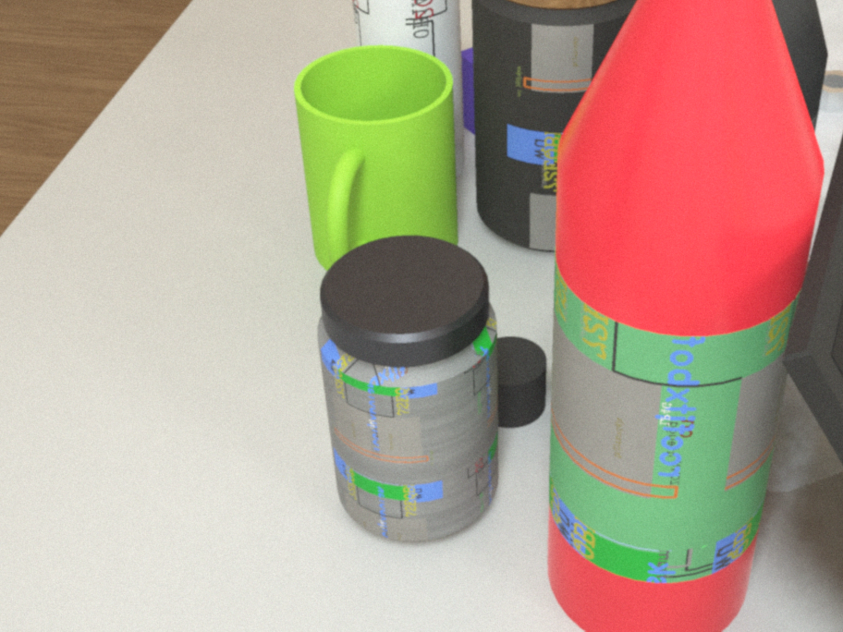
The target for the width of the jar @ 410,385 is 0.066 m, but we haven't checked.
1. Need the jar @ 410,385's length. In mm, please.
116 millimeters.
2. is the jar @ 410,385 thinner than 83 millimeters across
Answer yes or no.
Yes.
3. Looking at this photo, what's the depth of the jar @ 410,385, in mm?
425 millimeters.
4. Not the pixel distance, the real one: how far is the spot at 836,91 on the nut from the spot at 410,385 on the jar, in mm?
399 millimeters.
